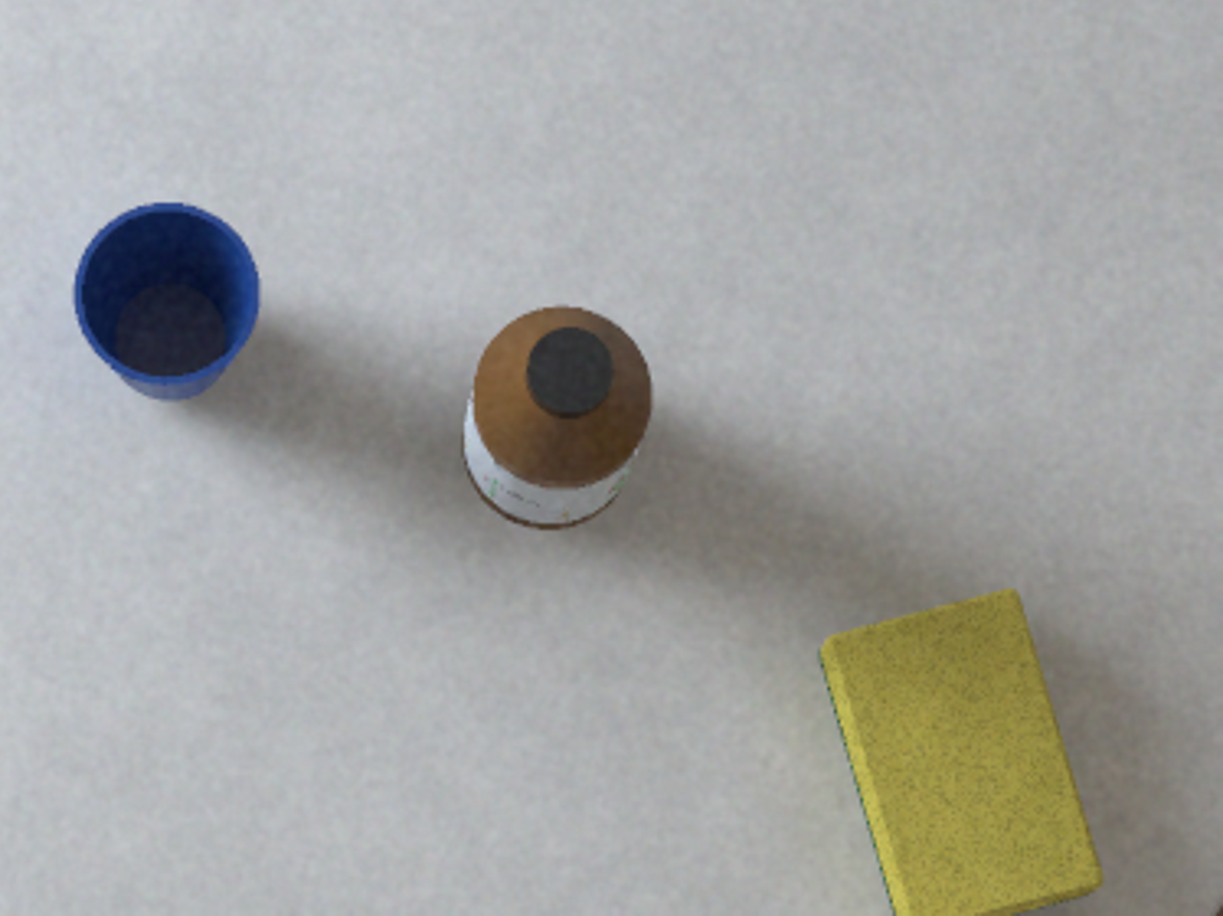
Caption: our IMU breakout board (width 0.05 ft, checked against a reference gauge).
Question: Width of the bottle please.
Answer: 0.2 ft.

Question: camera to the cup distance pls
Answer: 6.7 ft.

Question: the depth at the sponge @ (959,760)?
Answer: 6.4 ft.

